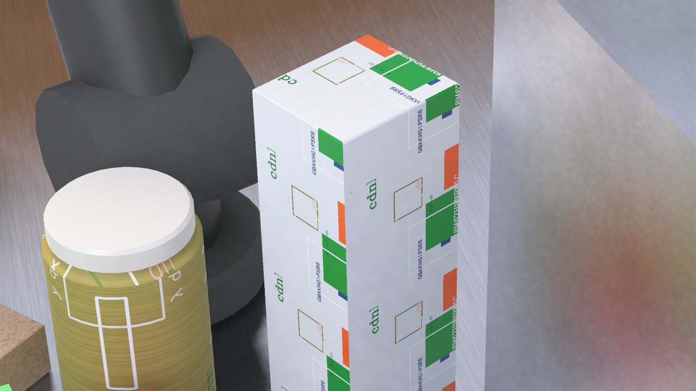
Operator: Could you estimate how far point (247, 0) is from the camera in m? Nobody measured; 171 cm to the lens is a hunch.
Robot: Approx. 1.426 meters
